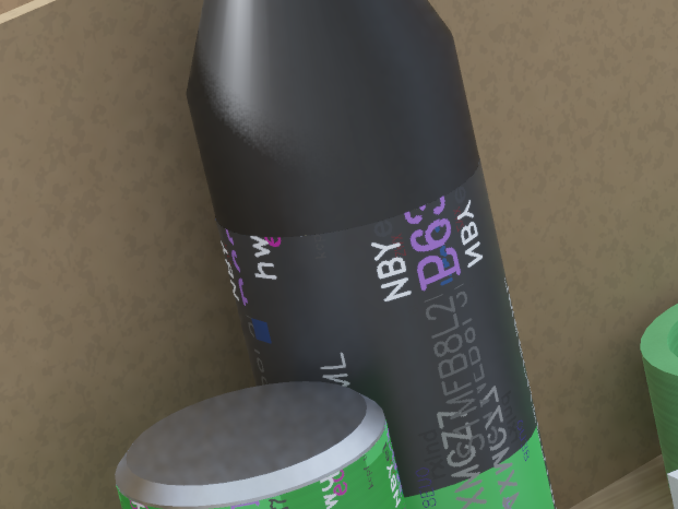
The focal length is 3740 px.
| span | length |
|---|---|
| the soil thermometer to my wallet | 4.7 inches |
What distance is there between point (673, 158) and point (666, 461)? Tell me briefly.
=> The vector from point (673, 158) to point (666, 461) has a length of 3.9 inches.
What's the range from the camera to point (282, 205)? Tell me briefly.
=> The camera sees point (282, 205) at a depth of 39.9 inches.
